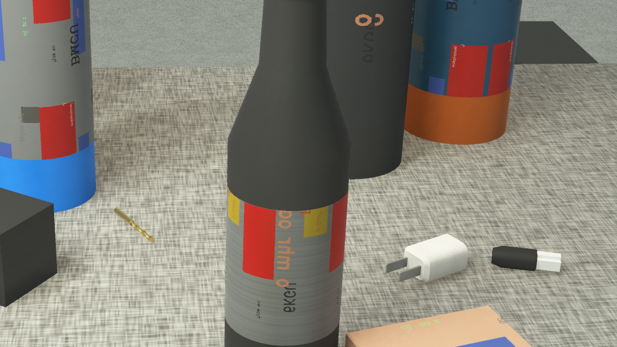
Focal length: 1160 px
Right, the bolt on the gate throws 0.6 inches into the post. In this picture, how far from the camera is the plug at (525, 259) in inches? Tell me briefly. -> It's about 29 inches away.
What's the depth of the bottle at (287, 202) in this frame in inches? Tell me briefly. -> 21.5 inches.
